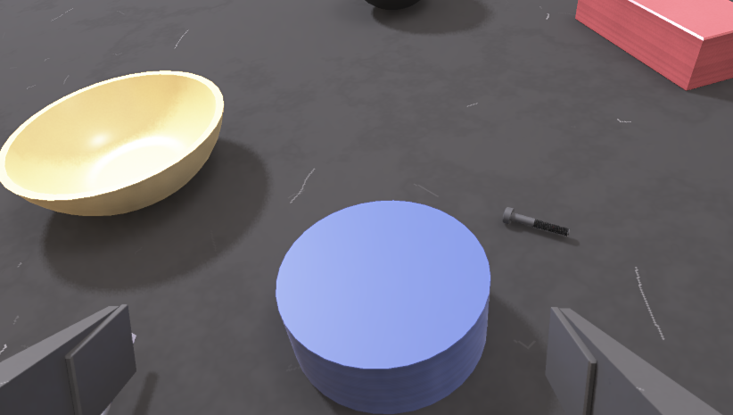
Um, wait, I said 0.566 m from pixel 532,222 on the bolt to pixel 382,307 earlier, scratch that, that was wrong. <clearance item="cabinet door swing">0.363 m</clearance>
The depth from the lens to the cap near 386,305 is 0.136 m.
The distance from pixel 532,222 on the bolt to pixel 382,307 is 0.07 m.
